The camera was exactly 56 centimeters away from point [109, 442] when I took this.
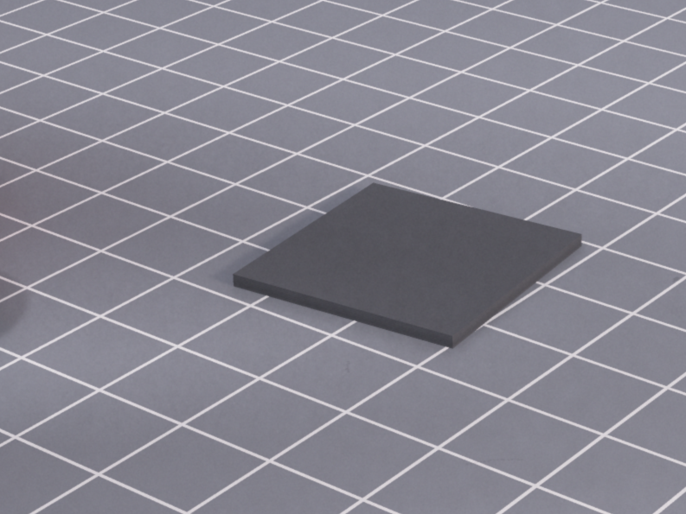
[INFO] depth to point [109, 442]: 56 centimeters
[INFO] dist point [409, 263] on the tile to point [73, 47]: 23 centimeters
